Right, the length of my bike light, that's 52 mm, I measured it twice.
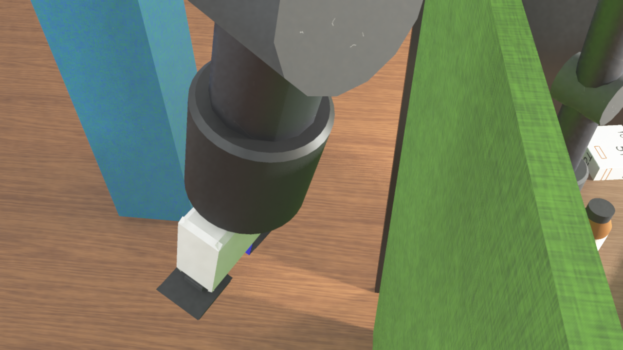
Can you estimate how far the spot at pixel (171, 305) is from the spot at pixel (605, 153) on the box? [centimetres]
around 115.8 cm
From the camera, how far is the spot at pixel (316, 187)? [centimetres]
around 182.2 cm
